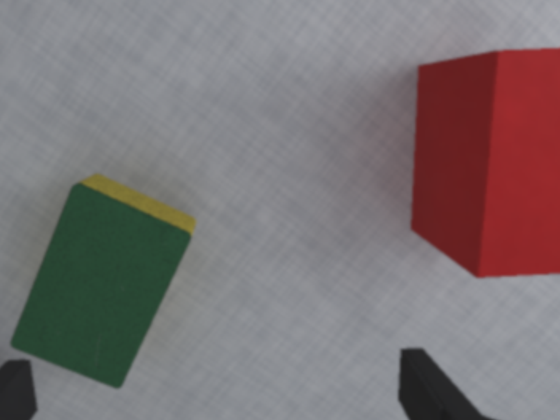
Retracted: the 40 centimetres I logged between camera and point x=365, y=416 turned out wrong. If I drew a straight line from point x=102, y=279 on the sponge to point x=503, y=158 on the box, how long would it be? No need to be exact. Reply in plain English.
Estimated: 20 centimetres.
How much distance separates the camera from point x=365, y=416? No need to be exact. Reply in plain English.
Close to 33 centimetres.
